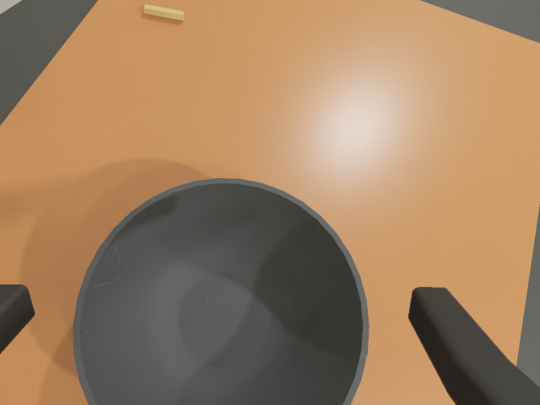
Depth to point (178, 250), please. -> It's about 22 centimetres away.
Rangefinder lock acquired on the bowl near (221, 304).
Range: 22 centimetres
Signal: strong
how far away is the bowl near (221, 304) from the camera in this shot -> The depth is 22 centimetres.
